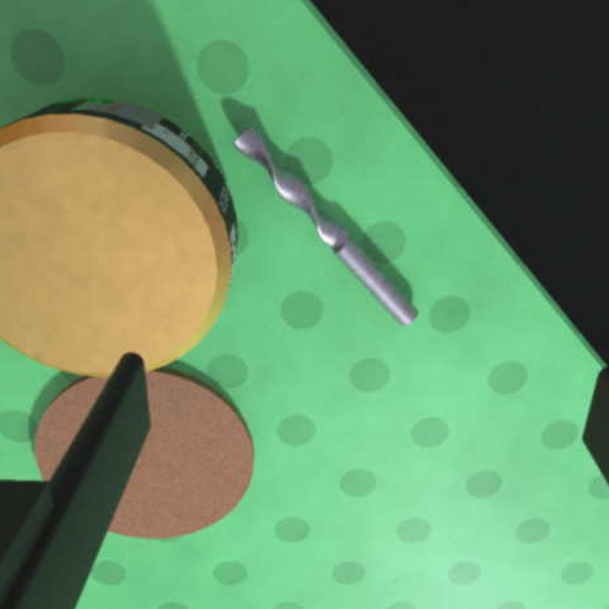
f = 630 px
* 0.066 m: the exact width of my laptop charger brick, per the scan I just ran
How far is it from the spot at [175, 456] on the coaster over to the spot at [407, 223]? ~0.133 m
